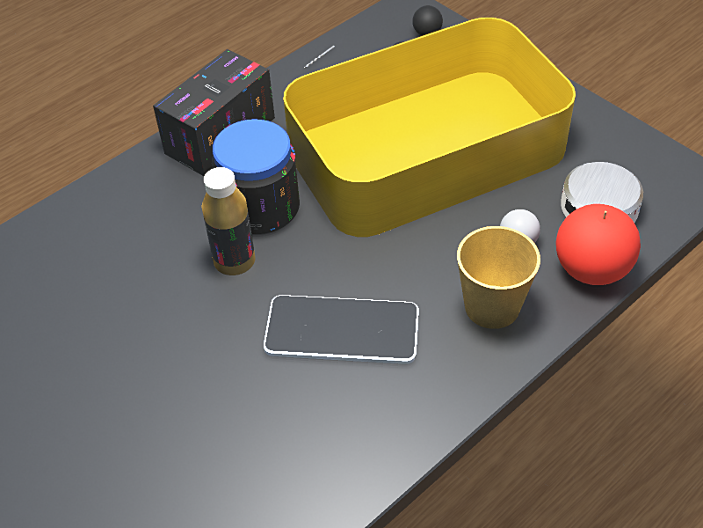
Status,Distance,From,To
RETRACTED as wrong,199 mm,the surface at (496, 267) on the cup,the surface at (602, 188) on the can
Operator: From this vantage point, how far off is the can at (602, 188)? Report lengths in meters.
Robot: ~1.075 m
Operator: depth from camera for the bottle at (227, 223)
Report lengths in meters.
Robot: ~0.997 m
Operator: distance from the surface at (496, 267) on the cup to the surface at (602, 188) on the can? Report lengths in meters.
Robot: ~0.16 m
